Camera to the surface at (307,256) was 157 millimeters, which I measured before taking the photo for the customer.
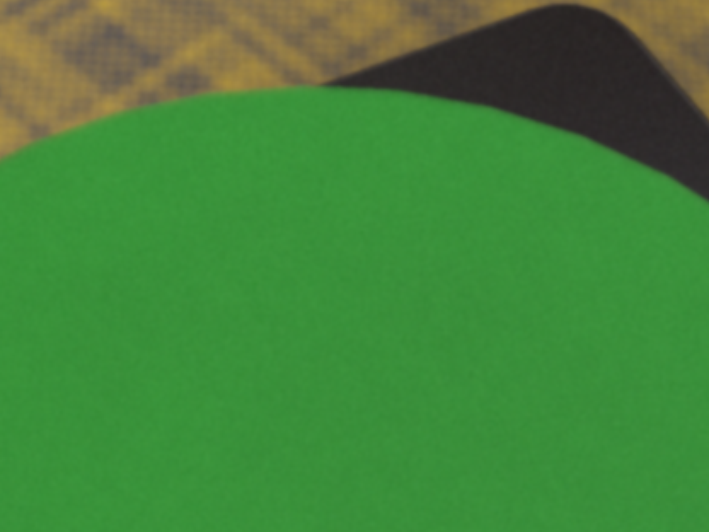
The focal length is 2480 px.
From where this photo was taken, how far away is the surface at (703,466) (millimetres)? 149
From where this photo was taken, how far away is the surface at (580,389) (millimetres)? 152
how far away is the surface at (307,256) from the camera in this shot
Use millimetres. 157
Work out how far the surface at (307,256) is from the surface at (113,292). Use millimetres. 13
